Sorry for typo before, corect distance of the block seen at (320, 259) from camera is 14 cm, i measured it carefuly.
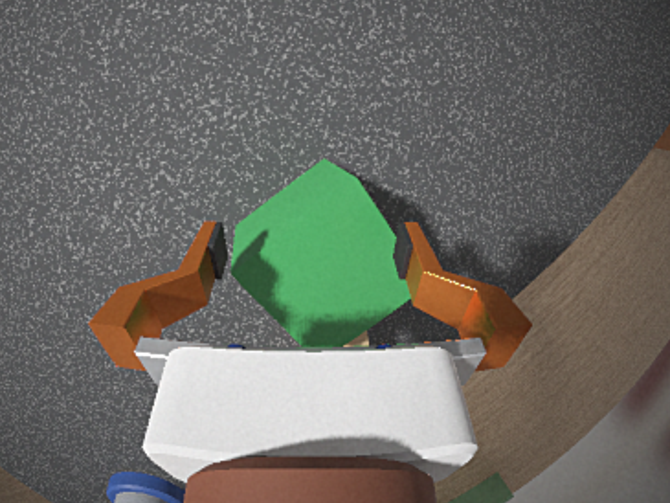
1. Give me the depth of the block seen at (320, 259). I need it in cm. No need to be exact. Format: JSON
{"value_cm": 14}
